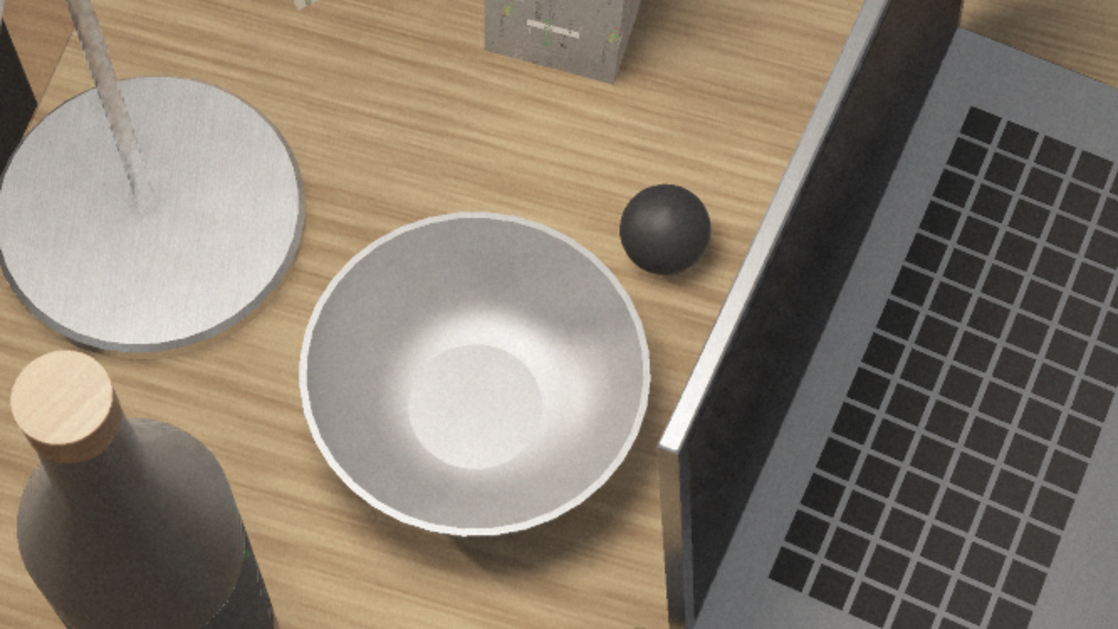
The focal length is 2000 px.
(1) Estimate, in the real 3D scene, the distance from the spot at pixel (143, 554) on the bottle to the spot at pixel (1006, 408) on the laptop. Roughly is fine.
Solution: around 17in
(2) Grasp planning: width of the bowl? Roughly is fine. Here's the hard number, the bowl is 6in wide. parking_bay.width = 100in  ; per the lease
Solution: 6in
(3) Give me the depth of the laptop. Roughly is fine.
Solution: around 36in
